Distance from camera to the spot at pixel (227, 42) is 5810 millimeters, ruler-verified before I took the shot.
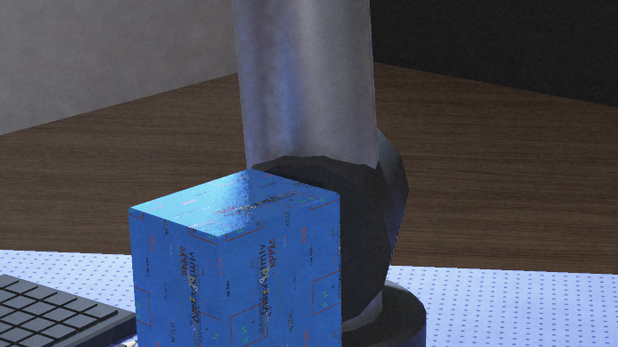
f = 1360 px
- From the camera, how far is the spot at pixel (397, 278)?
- approx. 1234 millimeters
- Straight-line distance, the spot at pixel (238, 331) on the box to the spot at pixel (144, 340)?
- approx. 81 millimeters
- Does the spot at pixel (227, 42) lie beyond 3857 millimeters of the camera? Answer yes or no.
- yes
